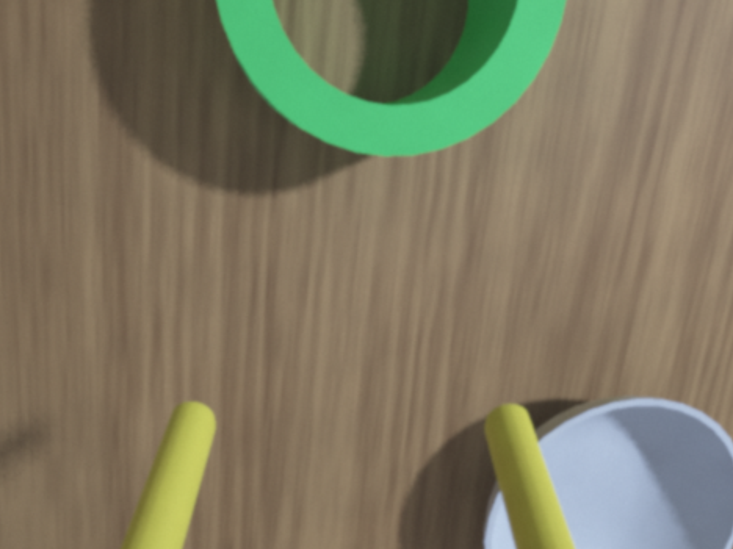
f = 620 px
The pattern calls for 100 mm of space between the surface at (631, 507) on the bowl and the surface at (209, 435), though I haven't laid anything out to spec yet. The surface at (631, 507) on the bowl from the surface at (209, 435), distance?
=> It's about 262 mm.
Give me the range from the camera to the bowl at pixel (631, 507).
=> The bowl at pixel (631, 507) sits about 305 mm away.
